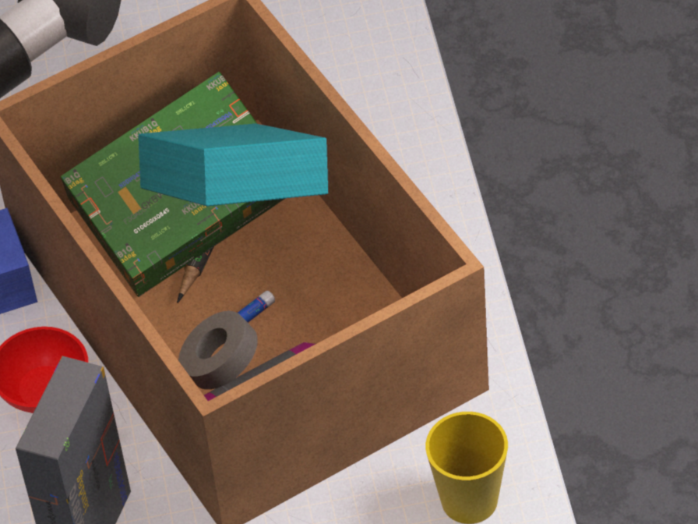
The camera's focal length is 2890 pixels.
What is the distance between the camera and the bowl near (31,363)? About 2.48 metres.
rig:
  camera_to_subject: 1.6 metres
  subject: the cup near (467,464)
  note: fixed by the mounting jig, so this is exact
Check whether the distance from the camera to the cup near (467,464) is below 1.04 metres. No.
